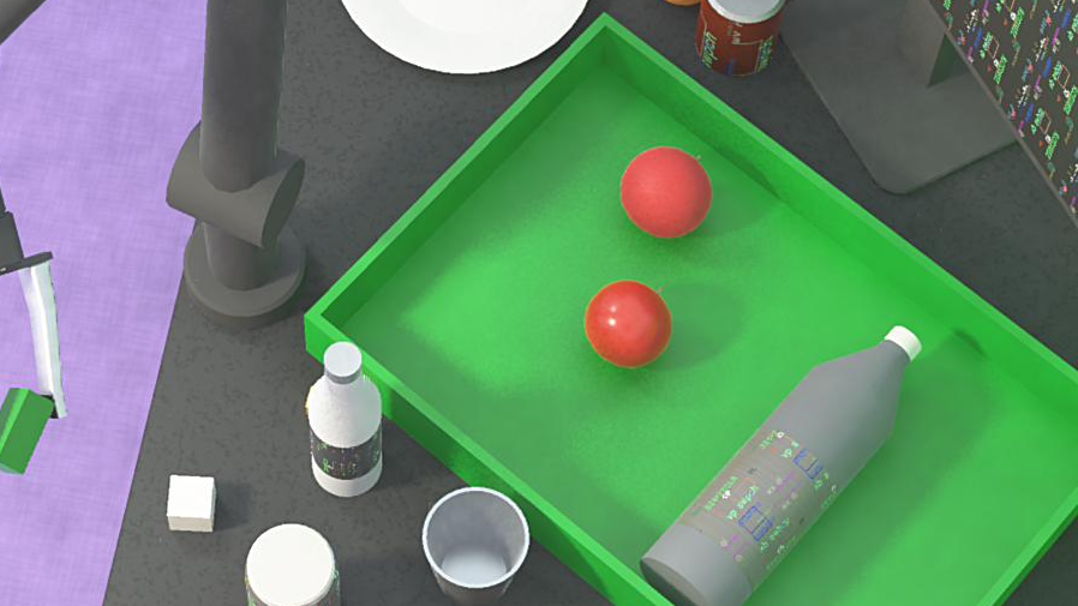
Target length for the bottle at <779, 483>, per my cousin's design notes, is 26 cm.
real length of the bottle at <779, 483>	32 cm.
